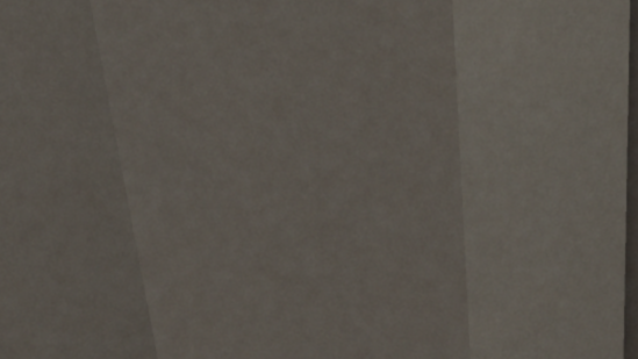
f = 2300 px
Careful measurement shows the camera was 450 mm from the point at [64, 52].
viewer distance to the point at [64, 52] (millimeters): 450
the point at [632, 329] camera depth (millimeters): 358
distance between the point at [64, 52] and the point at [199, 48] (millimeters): 123
